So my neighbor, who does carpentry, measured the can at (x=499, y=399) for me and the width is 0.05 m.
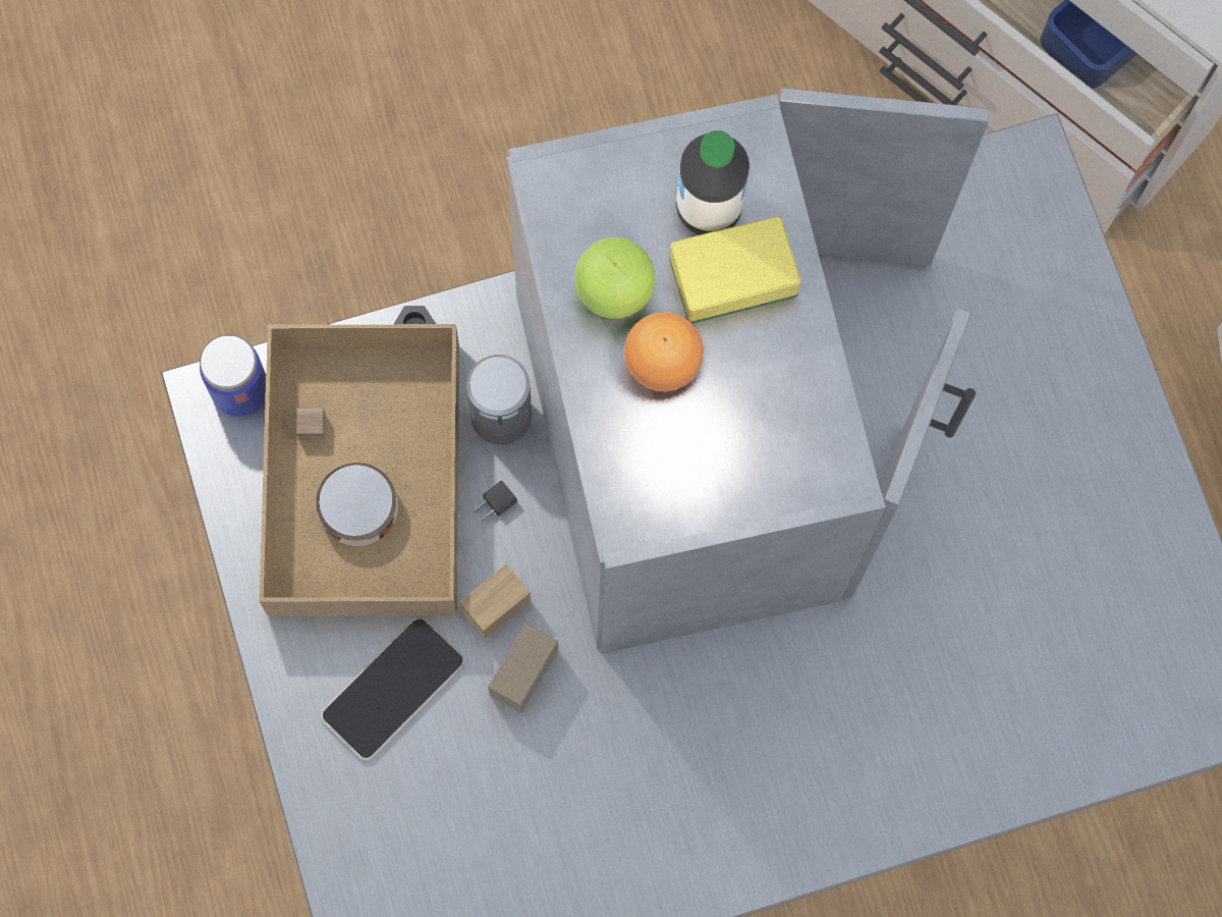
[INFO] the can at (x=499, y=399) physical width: 0.05 m.
